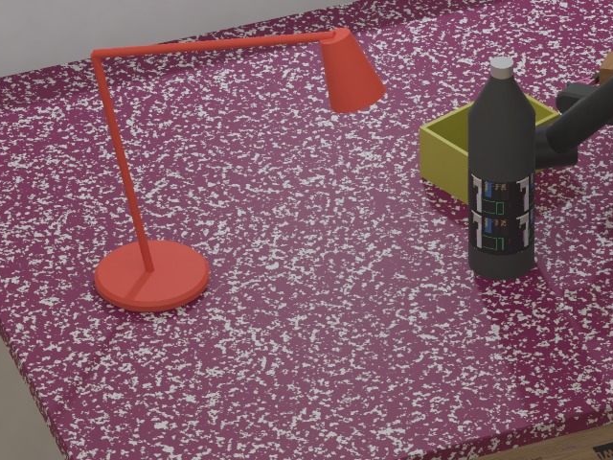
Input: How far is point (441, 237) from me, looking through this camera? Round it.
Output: Approximately 4.8 m.
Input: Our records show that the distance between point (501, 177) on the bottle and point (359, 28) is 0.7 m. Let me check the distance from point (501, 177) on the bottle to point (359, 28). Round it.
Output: 0.7 m, as you mentioned.
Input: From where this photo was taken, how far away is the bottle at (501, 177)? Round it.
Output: The depth is 4.6 m.
